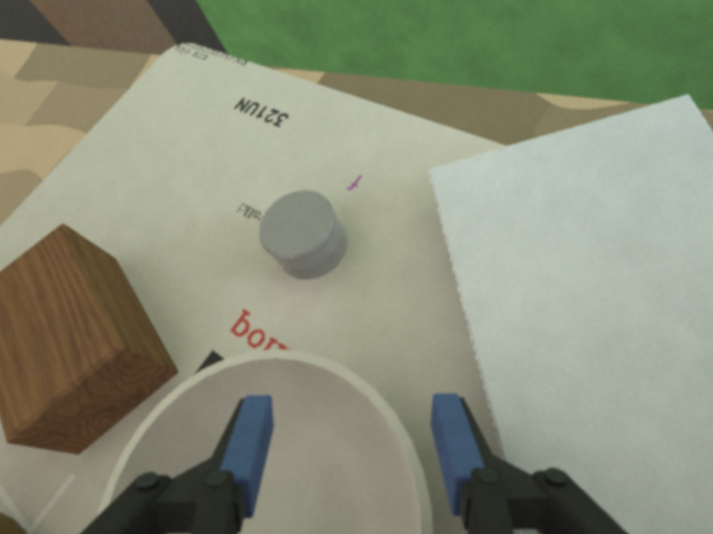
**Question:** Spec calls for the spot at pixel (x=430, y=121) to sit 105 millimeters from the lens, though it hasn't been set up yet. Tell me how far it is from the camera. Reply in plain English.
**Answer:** The spot at pixel (x=430, y=121) sits about 225 millimeters away.

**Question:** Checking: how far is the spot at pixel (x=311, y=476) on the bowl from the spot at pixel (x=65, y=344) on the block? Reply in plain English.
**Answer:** ~100 millimeters

